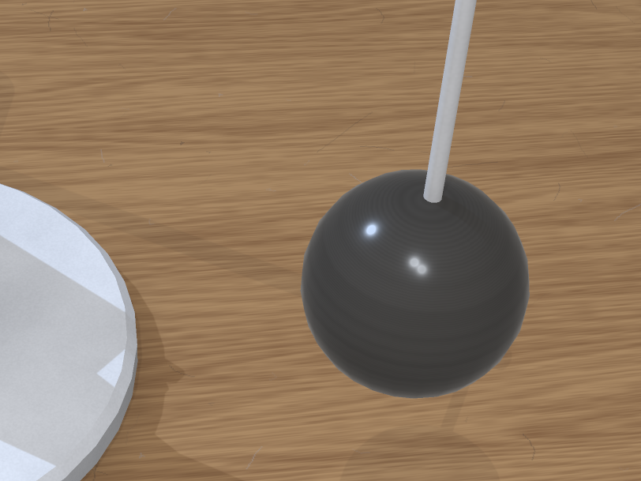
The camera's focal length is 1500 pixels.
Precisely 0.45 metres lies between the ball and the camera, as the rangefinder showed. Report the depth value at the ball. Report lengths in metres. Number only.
0.45

